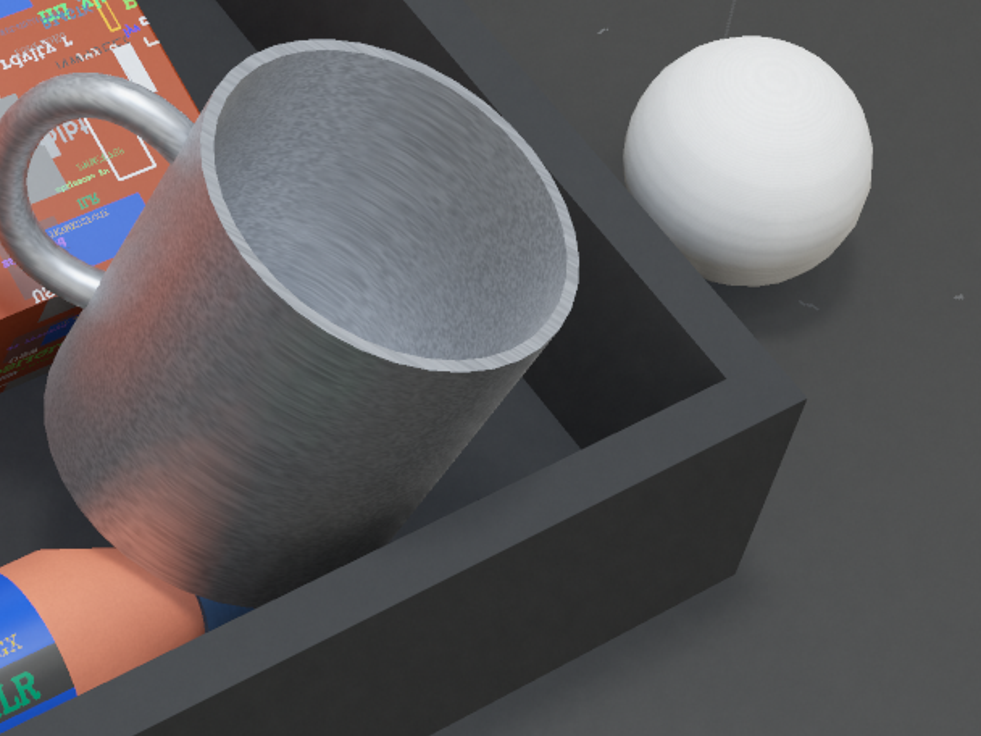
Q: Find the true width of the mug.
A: 125 mm.
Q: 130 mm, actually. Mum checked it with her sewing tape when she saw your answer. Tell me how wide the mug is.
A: 130 mm.
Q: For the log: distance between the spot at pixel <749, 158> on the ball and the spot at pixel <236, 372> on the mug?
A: 201 mm.
